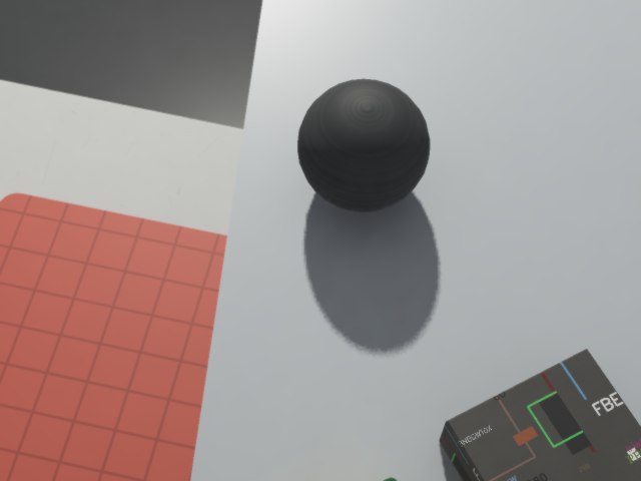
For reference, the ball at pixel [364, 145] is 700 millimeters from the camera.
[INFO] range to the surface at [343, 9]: 854 millimeters
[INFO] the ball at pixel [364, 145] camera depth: 700 millimeters
